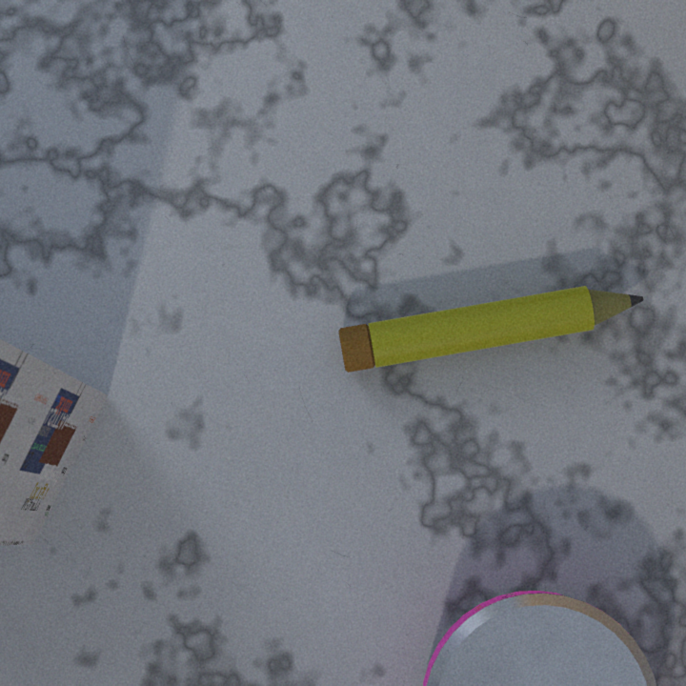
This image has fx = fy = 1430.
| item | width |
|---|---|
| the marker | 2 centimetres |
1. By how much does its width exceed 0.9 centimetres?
1.1 centimetres
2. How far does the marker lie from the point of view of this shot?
64.9 centimetres
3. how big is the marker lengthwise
14.1 centimetres
